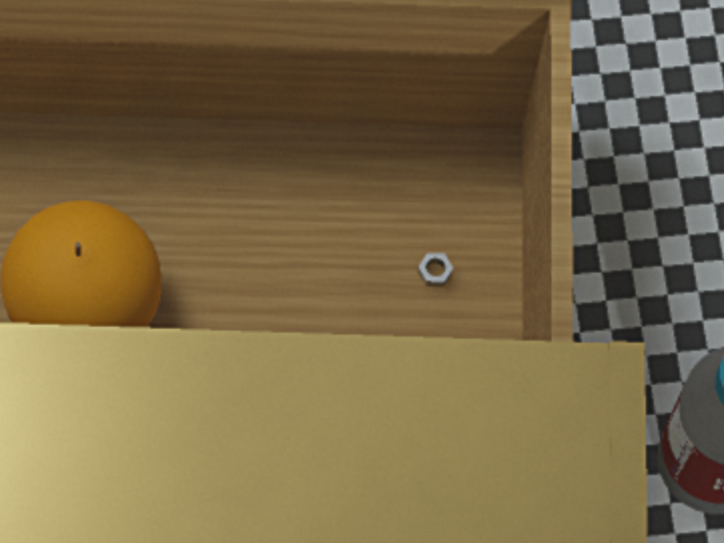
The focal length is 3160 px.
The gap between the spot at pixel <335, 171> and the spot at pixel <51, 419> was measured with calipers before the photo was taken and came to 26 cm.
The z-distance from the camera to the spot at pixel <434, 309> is 135 cm.
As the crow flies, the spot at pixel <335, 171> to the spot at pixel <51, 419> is 26 cm.
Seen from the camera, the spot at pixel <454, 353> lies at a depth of 117 cm.
